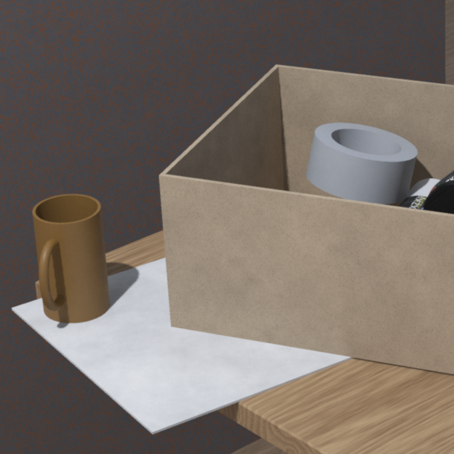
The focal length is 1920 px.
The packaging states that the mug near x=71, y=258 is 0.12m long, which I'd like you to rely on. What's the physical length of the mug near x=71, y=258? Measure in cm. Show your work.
Physical size = 12.0 cm (as stated)
There's nothing to calculate: the length is 12.0 cm.
